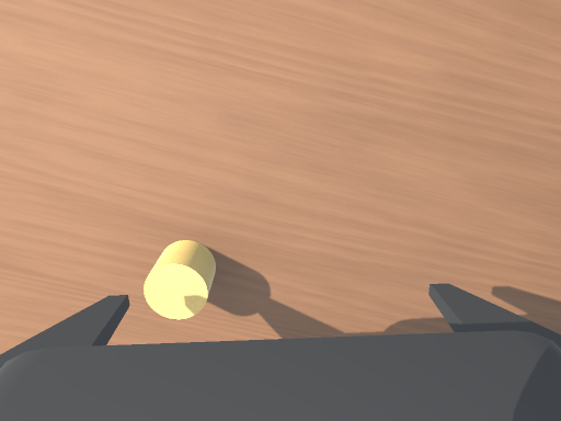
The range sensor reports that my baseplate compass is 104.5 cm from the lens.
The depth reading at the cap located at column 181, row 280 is 13.8 cm.
